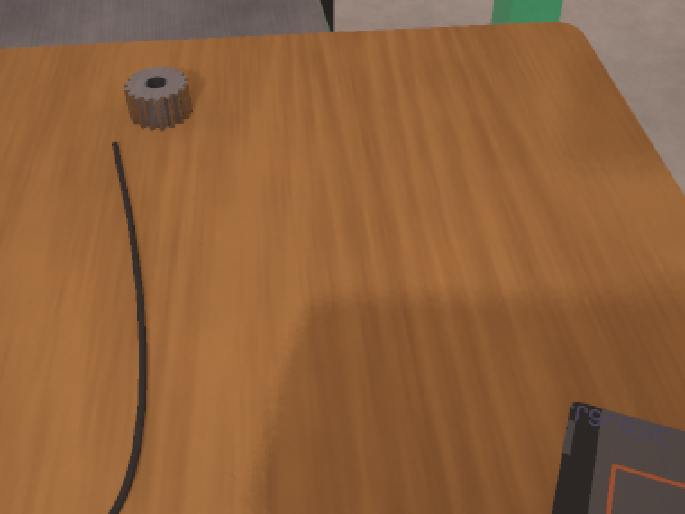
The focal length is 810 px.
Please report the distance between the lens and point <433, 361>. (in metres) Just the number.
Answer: 0.311
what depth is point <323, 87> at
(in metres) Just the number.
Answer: 0.444
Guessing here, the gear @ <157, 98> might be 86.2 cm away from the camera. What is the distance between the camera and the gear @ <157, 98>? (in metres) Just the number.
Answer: 0.404
